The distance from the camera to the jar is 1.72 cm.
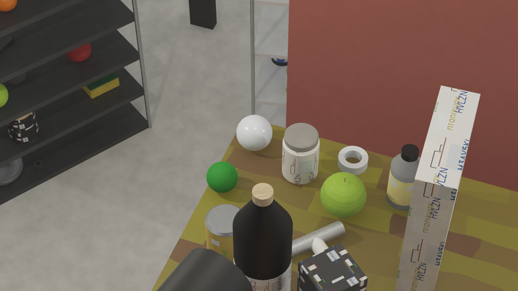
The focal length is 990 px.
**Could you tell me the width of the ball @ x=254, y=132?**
0.06m

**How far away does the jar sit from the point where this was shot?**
About 1.72m, going by the photo. Is 1.72 cm a typo?

